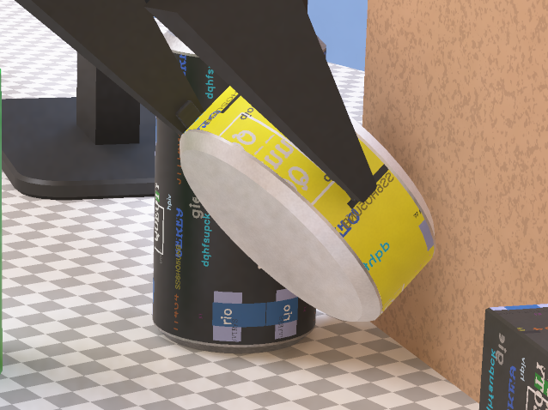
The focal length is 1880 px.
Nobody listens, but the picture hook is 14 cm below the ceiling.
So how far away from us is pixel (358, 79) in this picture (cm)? Approximately 131.6 cm
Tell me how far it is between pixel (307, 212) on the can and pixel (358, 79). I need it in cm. Approximately 76.5 cm
